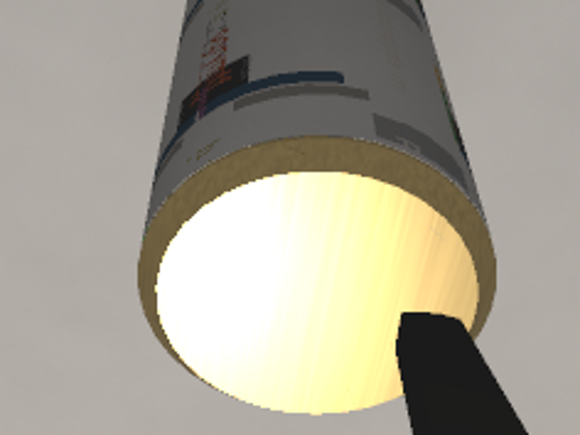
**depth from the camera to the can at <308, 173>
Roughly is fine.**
6in

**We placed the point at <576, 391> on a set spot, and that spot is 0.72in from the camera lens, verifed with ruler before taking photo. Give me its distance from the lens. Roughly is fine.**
0.72in can't be right. It looks like about 14in.

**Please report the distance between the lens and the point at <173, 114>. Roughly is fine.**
8in

